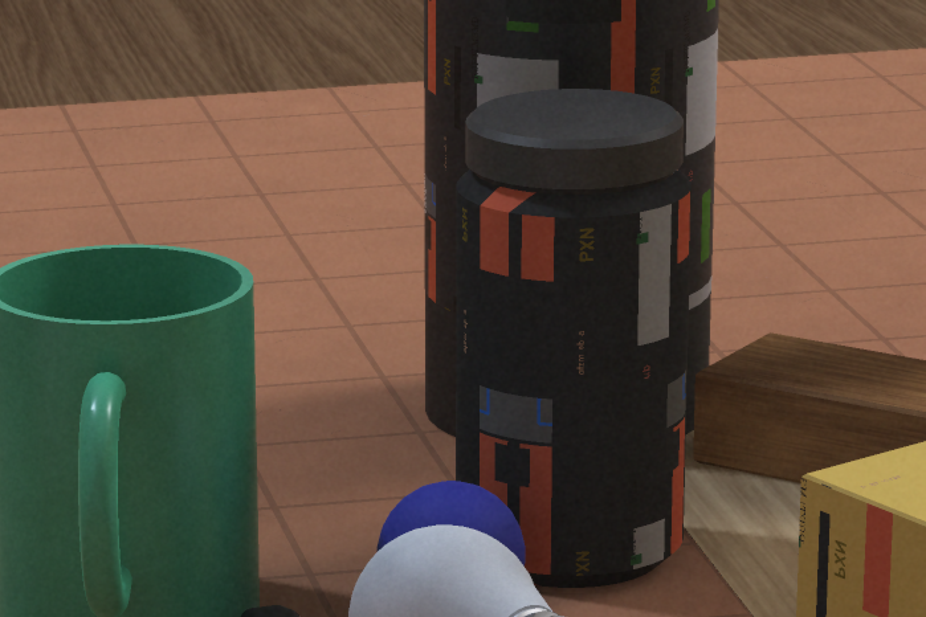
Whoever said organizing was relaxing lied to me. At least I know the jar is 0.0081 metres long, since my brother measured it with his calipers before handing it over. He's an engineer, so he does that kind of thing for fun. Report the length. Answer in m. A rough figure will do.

That 0.0081 metres doesn't fit this picture. I'd estimate 0.14 metres.

